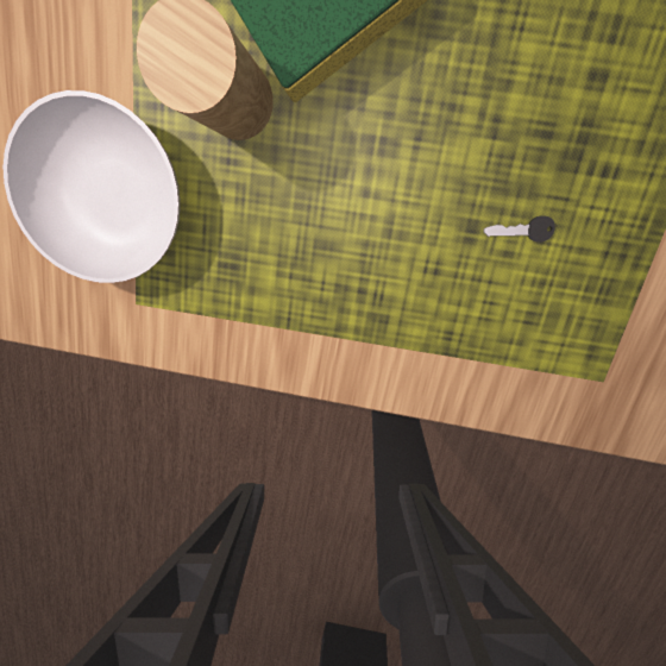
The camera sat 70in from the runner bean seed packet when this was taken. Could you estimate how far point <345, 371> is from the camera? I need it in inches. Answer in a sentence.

The distance between the lens and point <345, 371> is 13.6in.

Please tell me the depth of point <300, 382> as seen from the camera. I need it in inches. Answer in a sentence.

The depth of point <300, 382> is 13.9in.

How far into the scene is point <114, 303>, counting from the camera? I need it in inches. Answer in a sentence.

The z-distance from the camera to point <114, 303> is 13.5in.

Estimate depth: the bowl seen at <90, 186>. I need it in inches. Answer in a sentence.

Measured from the camera, the bowl seen at <90, 186> is 12.2in away.

